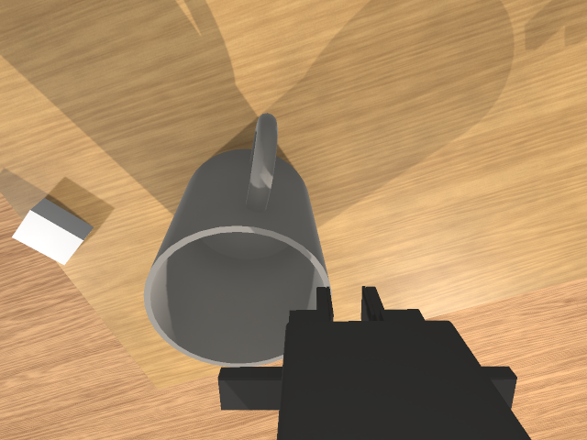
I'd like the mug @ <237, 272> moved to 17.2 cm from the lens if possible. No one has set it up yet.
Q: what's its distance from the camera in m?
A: I'd say 0.266 m.
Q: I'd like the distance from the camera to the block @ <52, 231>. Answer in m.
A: The depth is 0.243 m.
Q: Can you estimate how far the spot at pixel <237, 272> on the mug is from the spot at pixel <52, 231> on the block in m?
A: ~0.125 m
